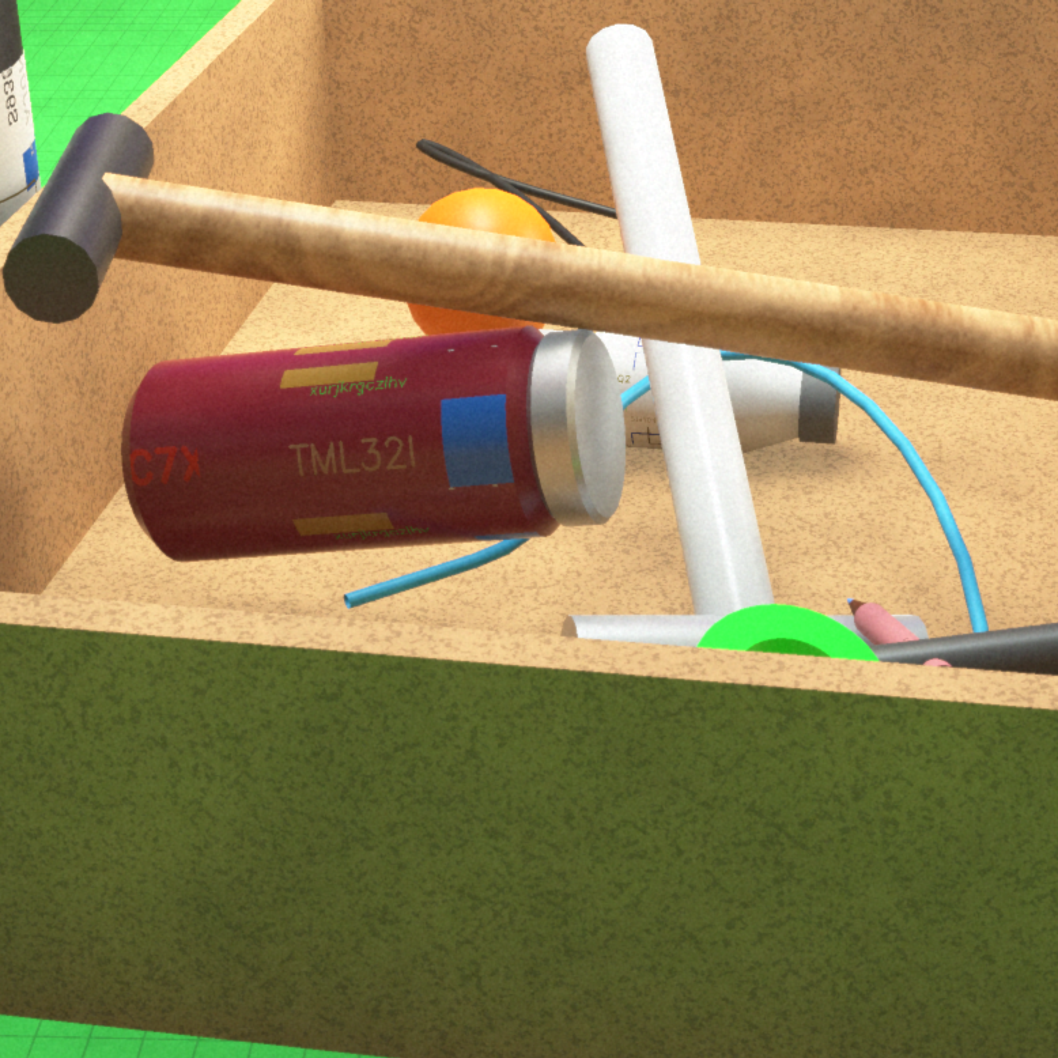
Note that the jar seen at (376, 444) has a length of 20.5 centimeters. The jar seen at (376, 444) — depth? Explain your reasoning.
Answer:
Physical span = 20.5 cm (given)
Edges: (122, 470), (623, 422)
Span in the image = sqrt((623 - 122)^2 + (470 - 422)^2) = 503 px
Focal length: about 2360 px
Distance from the camera = focal length * physical span / span in the image = 2360 * 20.5 / 503 = 96.2 cm
